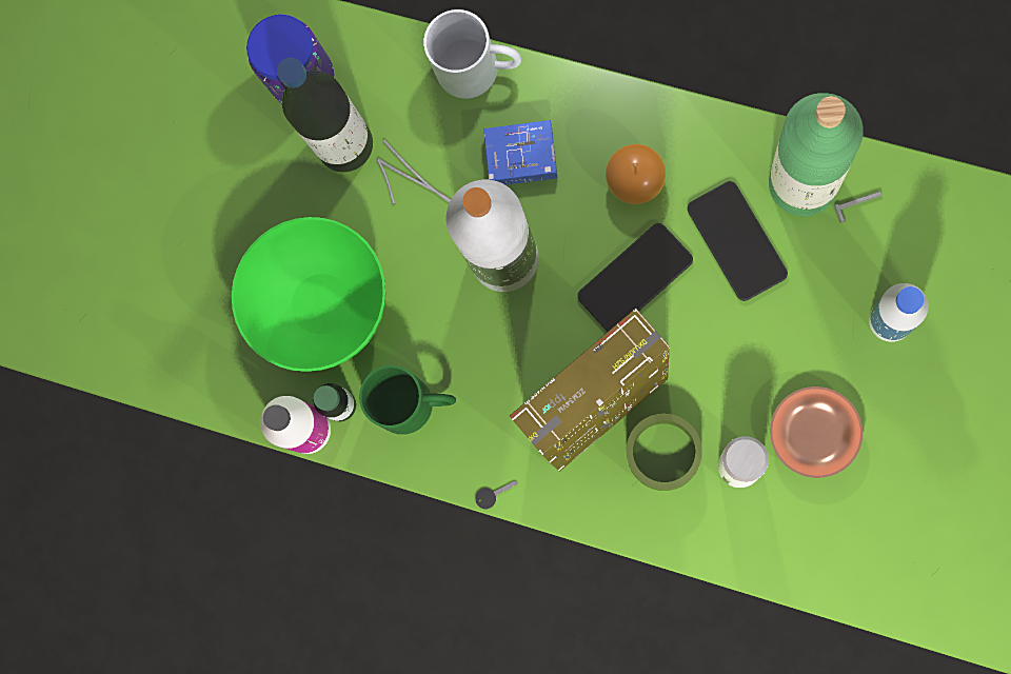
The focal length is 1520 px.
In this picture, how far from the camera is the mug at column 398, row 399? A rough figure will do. Somewhere near 1.9 m.
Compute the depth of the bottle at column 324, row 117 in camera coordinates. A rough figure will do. 1.8 m.
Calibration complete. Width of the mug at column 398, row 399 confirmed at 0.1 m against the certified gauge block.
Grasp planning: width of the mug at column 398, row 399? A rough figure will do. From what you told me, 0.1 m.
